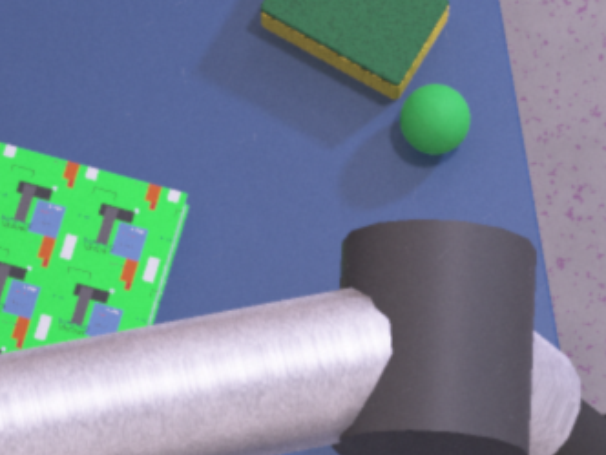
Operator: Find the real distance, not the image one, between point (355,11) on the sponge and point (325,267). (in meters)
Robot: 0.16
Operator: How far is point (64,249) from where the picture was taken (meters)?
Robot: 2.06
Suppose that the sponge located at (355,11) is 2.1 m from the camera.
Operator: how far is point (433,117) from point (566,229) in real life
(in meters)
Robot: 1.03
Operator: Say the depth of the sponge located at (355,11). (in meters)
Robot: 2.1
